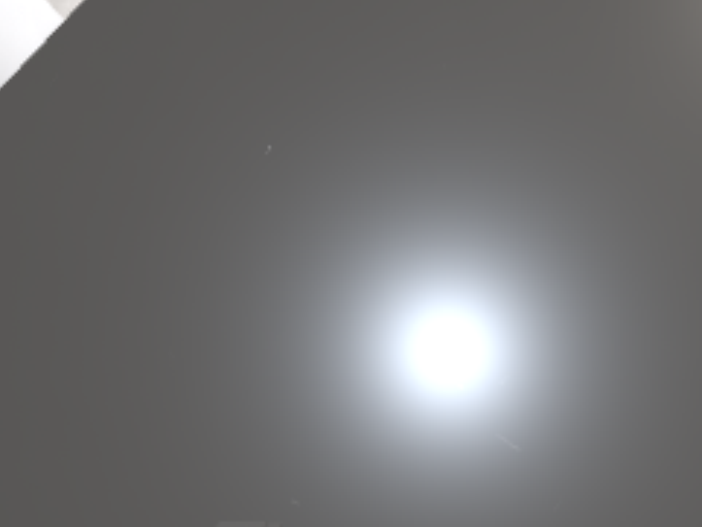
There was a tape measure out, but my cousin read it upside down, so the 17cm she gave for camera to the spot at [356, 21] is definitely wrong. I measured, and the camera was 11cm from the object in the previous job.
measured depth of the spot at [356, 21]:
23.6cm
